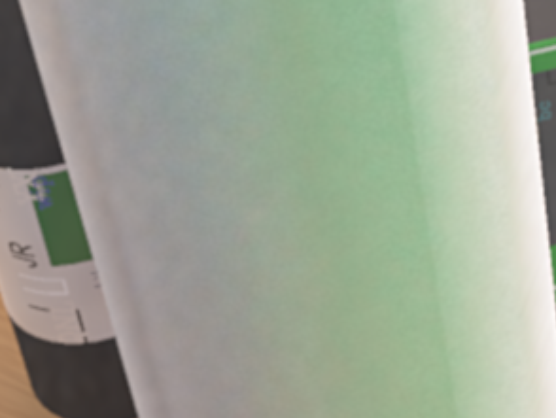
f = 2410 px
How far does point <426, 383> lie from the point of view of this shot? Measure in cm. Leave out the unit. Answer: 39.8
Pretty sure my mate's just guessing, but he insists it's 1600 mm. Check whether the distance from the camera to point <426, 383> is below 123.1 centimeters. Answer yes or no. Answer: yes
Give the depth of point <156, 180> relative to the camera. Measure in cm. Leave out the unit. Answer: 37
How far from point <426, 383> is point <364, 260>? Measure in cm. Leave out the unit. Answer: 3.2
